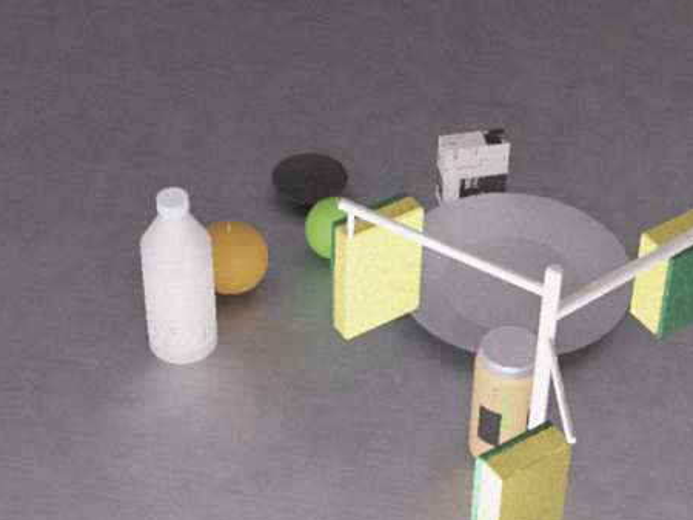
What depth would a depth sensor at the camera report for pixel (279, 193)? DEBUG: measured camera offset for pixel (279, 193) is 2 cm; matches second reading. Roughly 1.99m. The 2 cm figure must have the wrong number or unit.
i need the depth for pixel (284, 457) 1.74m
